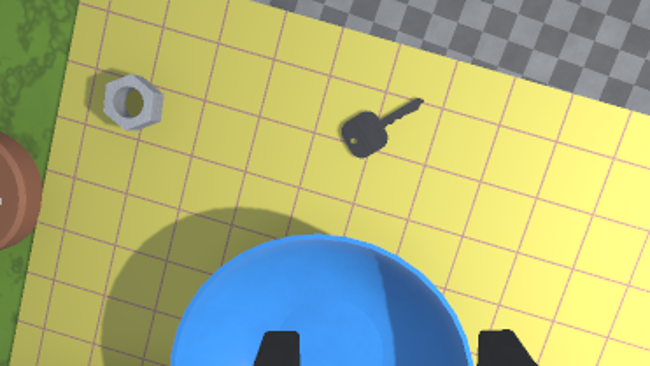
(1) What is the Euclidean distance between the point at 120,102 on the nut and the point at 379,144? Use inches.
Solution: Looks like 7 inches.
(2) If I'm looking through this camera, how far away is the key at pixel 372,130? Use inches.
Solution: It's roughly 14.1 inches from the lens.
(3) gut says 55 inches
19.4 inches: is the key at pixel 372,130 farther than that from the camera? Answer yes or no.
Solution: no
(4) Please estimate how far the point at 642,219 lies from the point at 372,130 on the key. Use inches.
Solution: Straight line: 7.5 inches.
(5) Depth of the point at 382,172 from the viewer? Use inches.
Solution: I'd say 14.3 inches.
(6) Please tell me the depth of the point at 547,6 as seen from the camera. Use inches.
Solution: Close to 36.4 inches.
